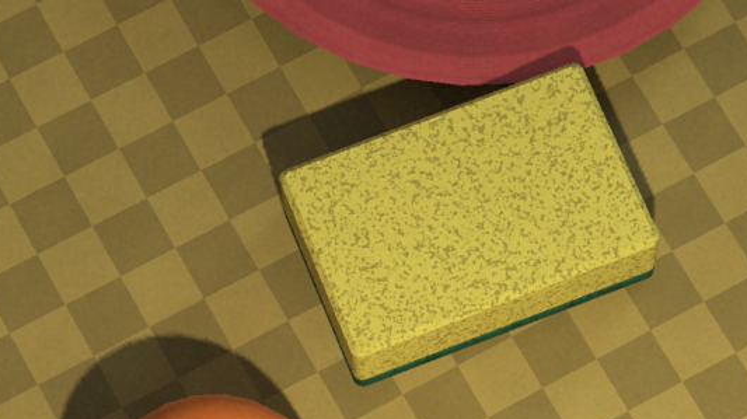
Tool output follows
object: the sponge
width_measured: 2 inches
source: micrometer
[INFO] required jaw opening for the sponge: 2 inches
